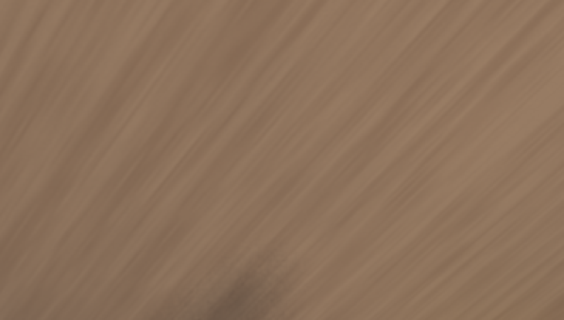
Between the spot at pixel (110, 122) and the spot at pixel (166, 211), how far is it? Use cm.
Just about 2.9 centimeters.
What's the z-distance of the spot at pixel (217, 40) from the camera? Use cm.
Roughly 19.7 centimeters from the viewpoint.
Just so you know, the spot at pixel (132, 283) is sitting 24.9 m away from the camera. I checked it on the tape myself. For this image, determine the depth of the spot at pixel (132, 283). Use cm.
24.9 m can't be right. It looks like about 24.9 centimeters.
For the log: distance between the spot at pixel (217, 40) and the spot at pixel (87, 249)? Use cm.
Around 7 centimeters.
